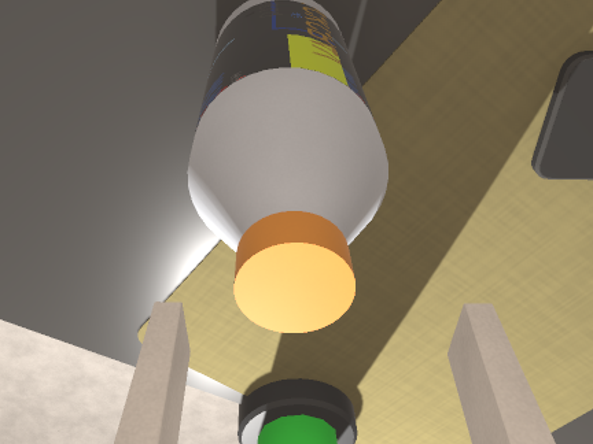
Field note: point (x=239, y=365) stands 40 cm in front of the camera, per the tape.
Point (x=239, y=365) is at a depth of 40 cm.
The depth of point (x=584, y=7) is 26.5 cm.
